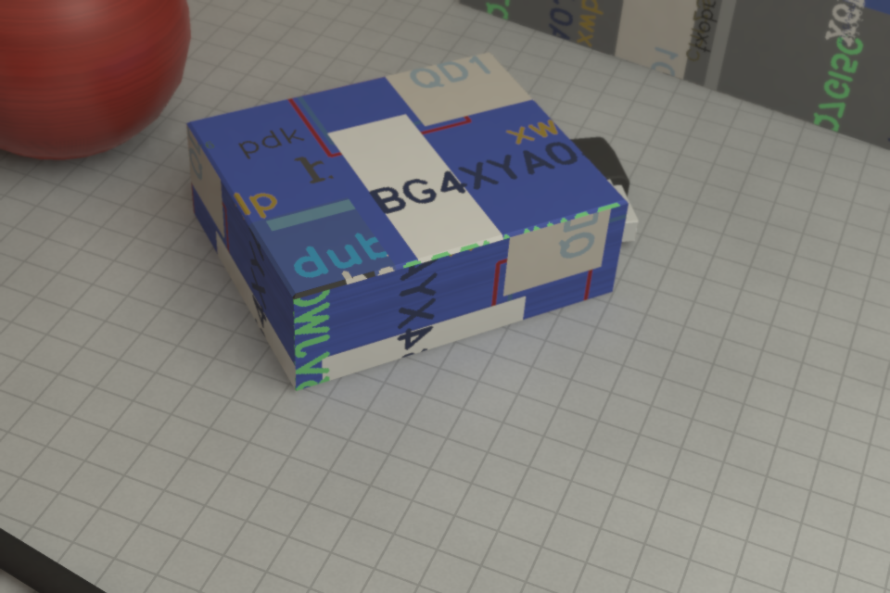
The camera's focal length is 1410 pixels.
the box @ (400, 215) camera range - 31.7 centimetres
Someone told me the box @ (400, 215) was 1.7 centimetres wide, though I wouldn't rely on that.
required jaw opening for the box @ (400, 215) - 9 centimetres
